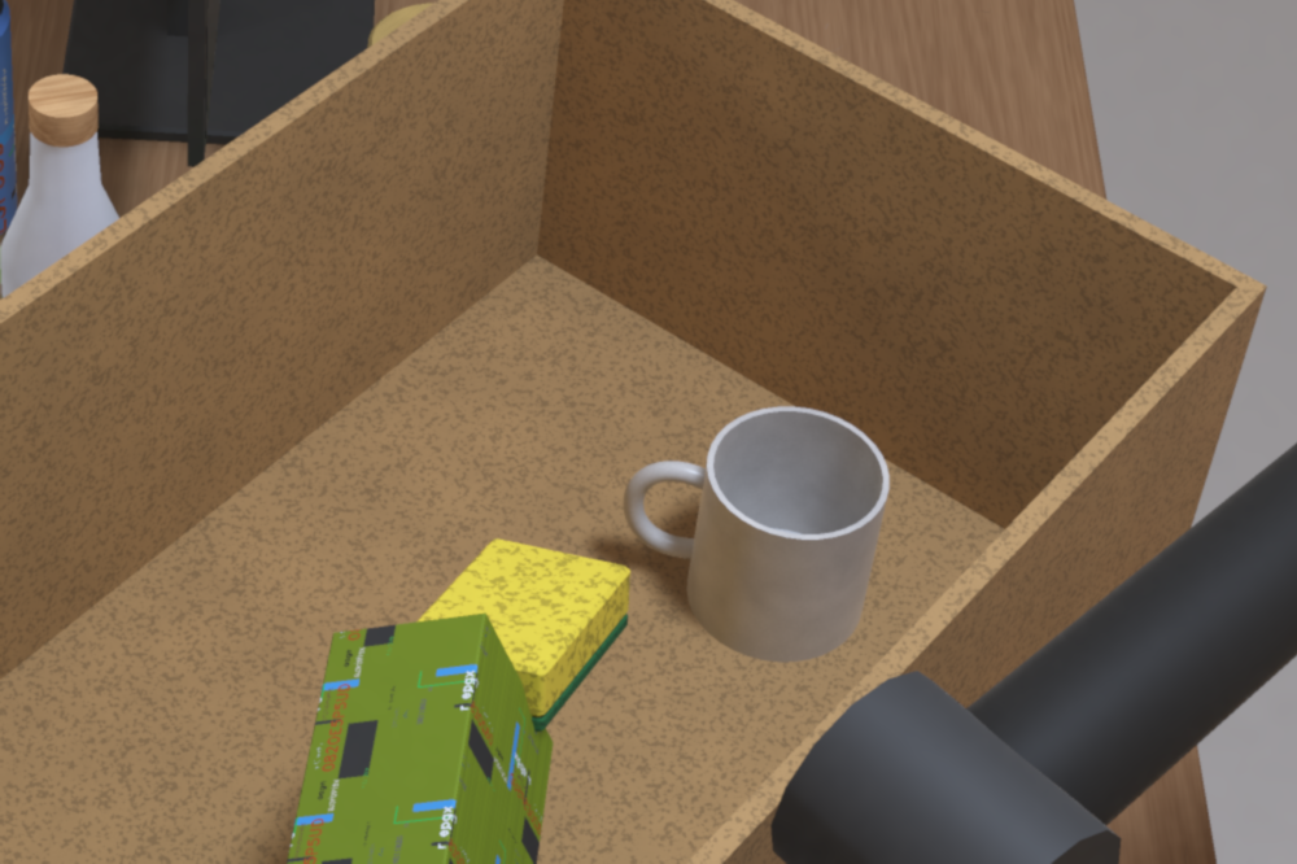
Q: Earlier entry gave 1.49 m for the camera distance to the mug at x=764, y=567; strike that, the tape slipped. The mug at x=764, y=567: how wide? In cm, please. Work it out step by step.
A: Distance ≈ 152.2 cm
Edges: (688, 585), (888, 479)
Apparent span = sqrt((888 - 688)^2 + (585 - 479)^2) = 226 px
Focal length ≈ 3200 px
Real span = distance * apparent span / focal length = 152.2 * 226 / 3200 = 10.7 cm
